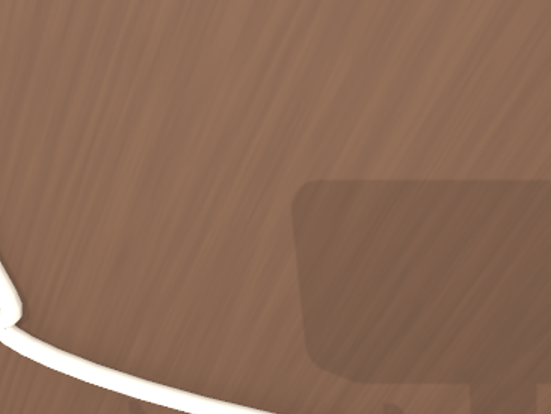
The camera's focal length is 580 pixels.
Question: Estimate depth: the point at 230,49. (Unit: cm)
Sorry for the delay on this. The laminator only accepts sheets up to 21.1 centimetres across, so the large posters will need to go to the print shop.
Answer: 12.5 centimetres.

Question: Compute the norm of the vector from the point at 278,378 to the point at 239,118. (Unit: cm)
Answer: 7.5 centimetres.

